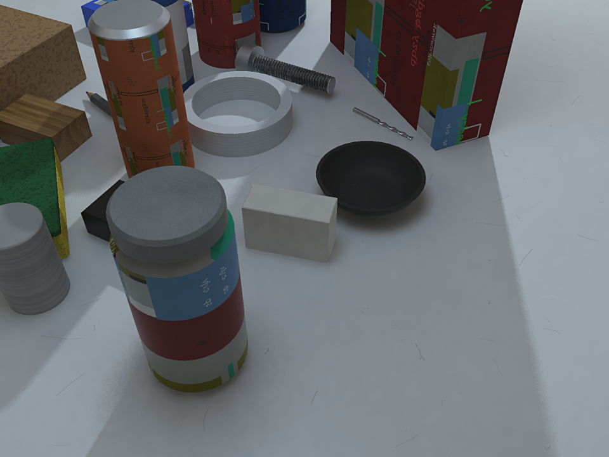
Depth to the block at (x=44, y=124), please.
The distance between the lens and the block at (x=44, y=124) is 19.7 inches.
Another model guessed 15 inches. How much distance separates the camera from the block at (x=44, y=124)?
The block at (x=44, y=124) is at a depth of 19.7 inches.
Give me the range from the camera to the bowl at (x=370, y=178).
In camera coordinates, the bowl at (x=370, y=178) has a depth of 19 inches.
